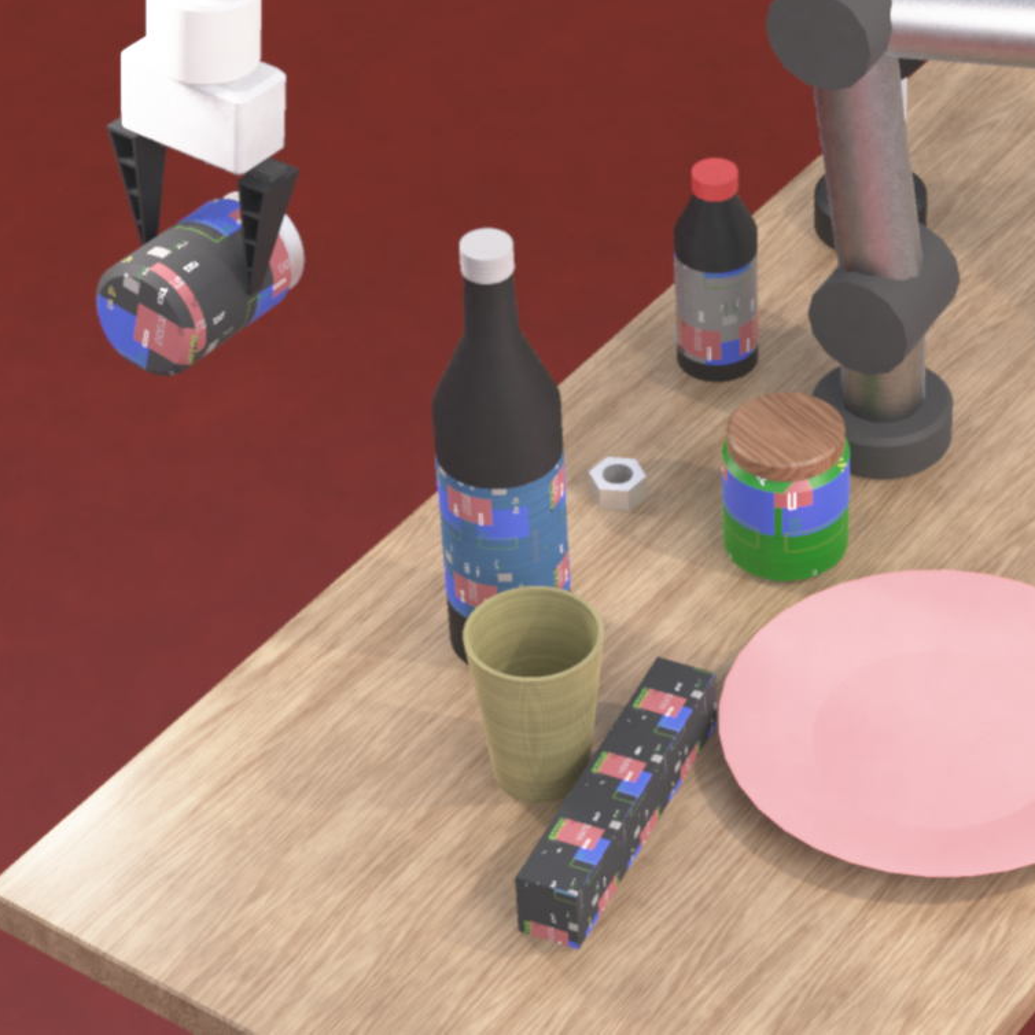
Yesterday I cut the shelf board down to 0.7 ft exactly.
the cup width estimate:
0.2 ft.
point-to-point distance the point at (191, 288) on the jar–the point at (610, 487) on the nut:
1 ft.
